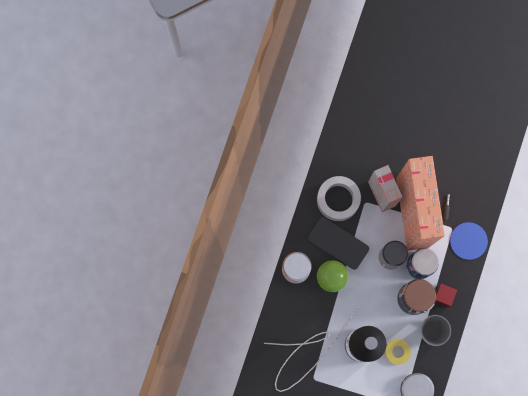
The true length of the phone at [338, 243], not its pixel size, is 0.5 feet.
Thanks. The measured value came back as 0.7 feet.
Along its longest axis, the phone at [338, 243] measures 0.7 feet.
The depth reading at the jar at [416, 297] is 13.6 feet.
